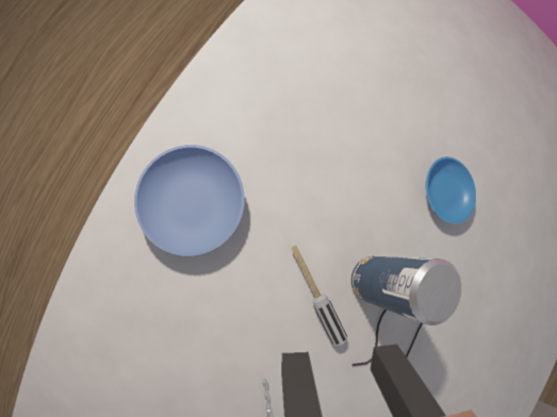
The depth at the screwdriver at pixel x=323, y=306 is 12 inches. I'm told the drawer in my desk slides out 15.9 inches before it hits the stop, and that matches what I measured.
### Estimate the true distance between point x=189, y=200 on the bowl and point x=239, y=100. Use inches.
5 inches

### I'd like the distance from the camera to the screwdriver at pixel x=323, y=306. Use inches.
You said it's 12 inches.

